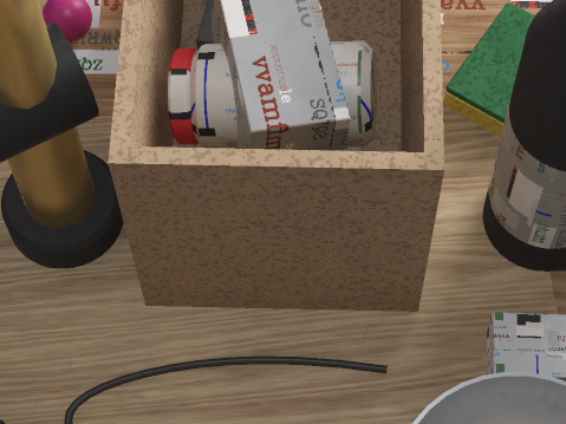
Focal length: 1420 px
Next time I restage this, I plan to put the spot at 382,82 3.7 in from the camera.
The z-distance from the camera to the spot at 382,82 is 44.2 in.
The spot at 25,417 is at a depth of 39.6 in.
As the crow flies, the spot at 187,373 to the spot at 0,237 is 7.1 in.
